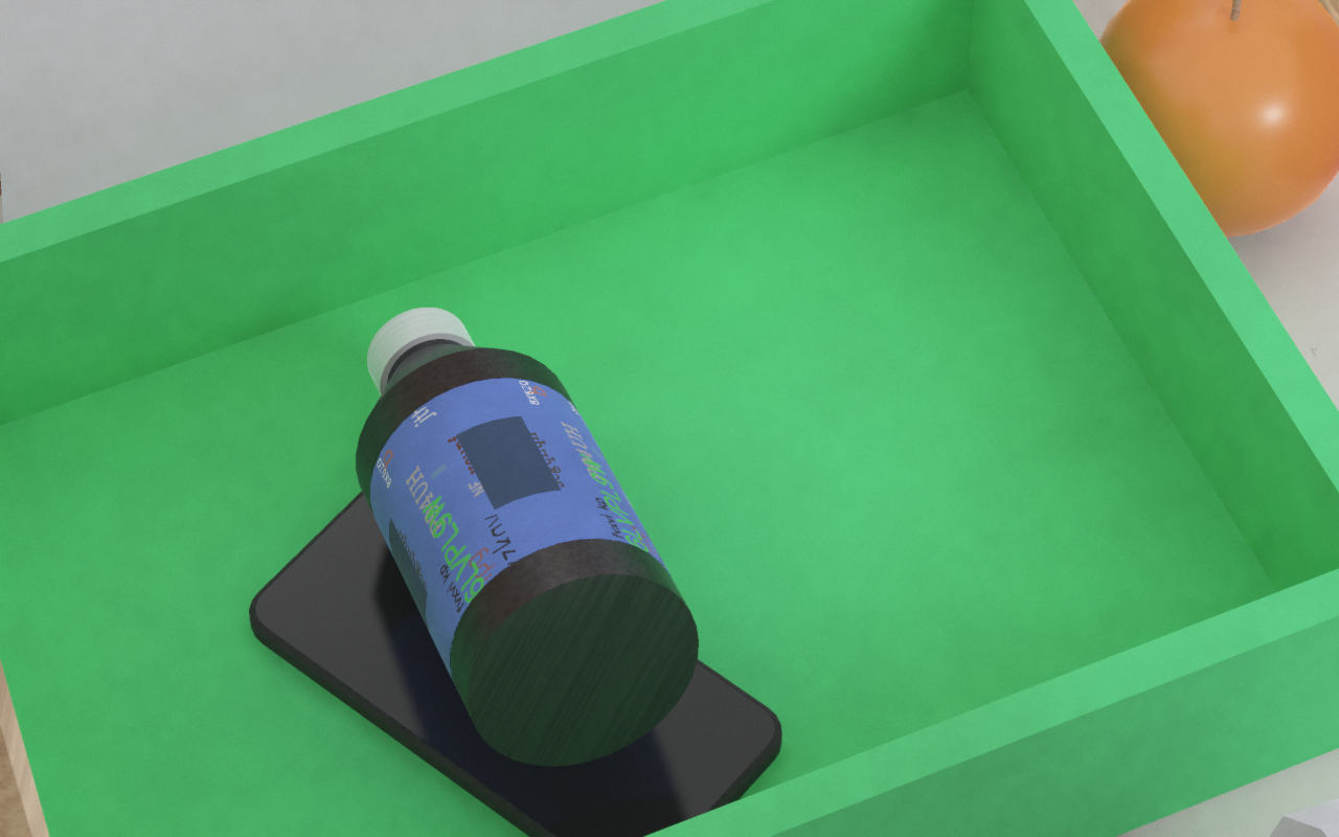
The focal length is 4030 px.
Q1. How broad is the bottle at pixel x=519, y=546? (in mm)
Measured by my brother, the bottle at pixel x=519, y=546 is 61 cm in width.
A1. Roughly 61 mm. The 61 cm figure must have the wrong number or unit.

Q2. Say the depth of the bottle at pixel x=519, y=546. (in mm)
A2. That's 1025 mm.

